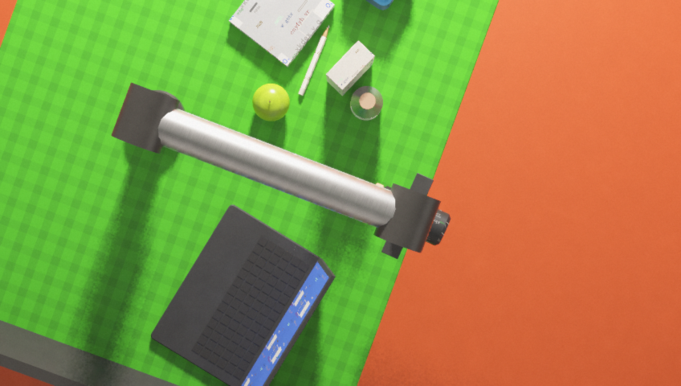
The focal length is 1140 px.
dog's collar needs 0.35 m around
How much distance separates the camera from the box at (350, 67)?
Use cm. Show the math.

Physical span ~ 4.7 cm
Opposite edges: (340, 58), (359, 76)
Apparent span = sqrt((359 - 340)**2 + (76 - 58)**2) = 26 px
Depth = focal length * physical span / apparent span = 1140 * 4.7 / 26 = 206.1 cm
